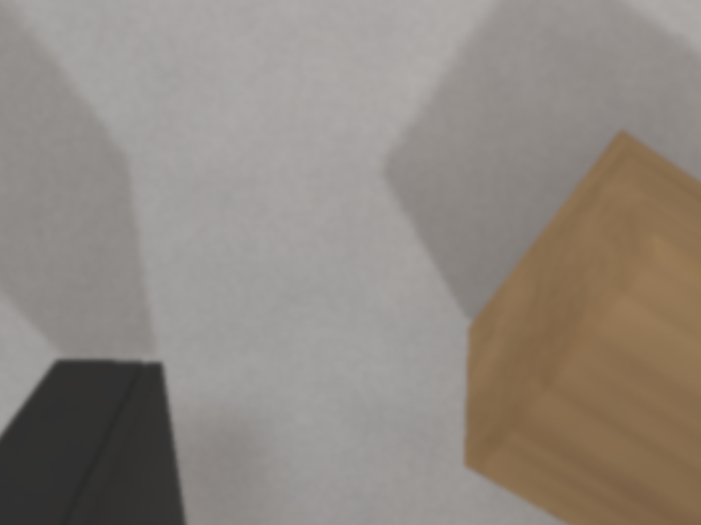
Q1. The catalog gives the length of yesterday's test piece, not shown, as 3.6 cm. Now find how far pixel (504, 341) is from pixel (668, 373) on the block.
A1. About 1.8 cm

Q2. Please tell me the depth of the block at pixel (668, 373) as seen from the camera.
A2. About 9 cm

